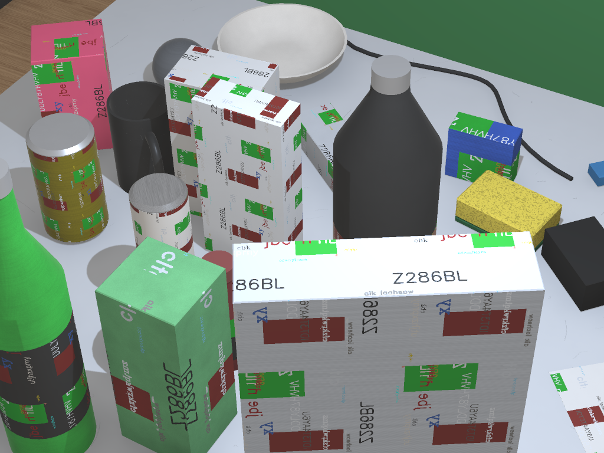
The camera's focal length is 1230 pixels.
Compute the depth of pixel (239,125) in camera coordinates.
1099 millimeters
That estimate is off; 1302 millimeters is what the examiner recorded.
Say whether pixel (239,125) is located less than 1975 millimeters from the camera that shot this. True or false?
true
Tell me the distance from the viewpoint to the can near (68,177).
1402 millimeters
